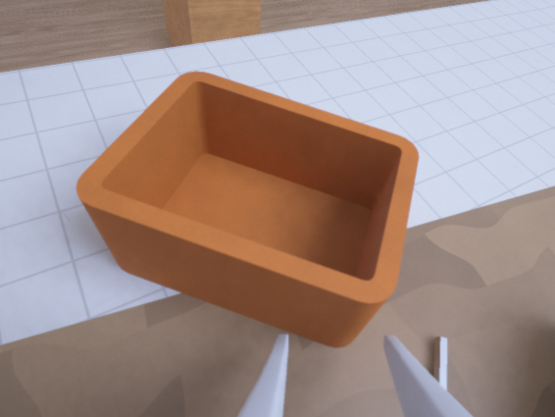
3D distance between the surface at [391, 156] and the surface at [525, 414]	0.116 m
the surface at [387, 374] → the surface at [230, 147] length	0.127 m
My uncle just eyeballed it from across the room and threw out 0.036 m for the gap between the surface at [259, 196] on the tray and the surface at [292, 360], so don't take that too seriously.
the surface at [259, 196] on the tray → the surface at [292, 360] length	0.08 m
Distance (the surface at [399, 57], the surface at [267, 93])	0.173 m
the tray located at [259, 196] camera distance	0.181 m
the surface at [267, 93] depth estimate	0.161 m
